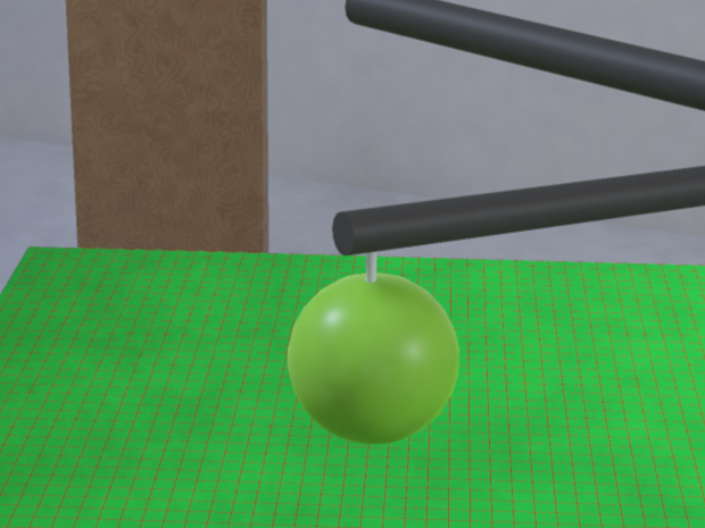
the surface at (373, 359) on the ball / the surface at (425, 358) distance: 1.3 cm
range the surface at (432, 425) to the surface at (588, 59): 36.7 cm
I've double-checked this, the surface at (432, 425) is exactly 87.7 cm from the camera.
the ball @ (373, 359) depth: 44.5 cm
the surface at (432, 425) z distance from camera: 87.7 cm
